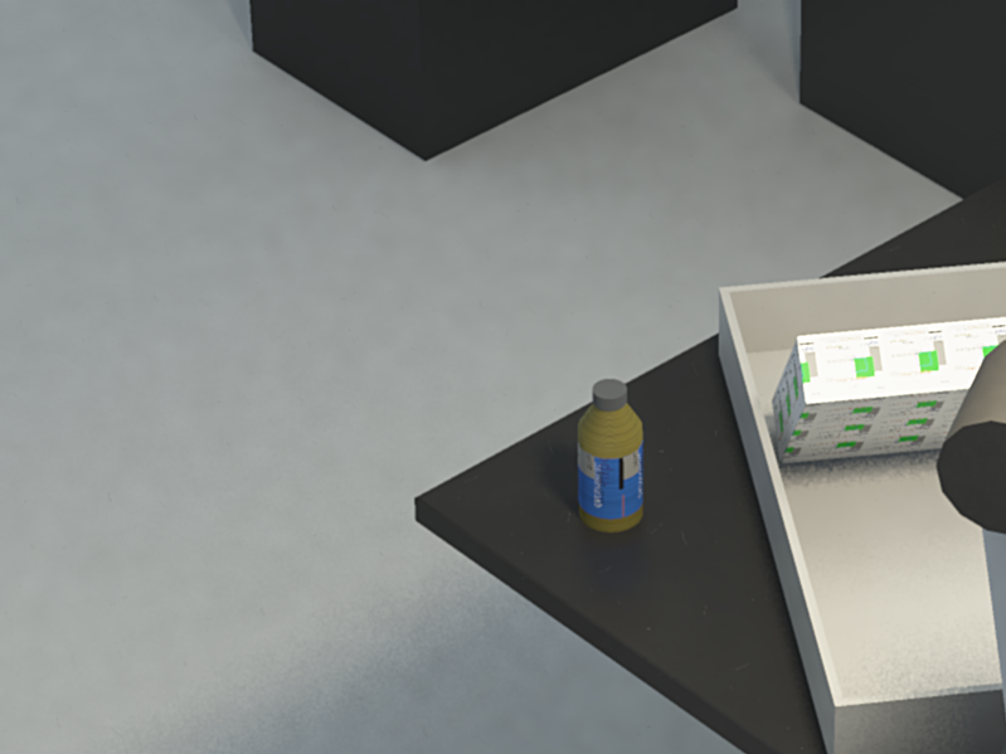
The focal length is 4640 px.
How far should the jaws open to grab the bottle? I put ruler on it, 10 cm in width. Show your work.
True span = 10.0 cm (your figure)
There's nothing to calculate: the width is 10.0 cm.
